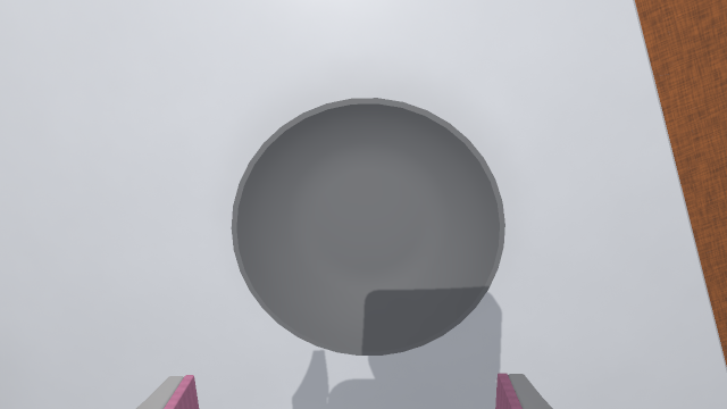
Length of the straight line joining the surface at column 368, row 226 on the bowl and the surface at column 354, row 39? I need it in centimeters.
11.2 centimetres
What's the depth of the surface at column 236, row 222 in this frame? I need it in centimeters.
It's 25.4 centimetres away.
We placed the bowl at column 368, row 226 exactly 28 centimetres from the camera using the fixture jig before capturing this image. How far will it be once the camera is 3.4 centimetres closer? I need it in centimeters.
That would be 24.6 centimetres.
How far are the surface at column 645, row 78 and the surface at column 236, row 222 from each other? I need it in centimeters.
It comes to 24.3 centimetres.
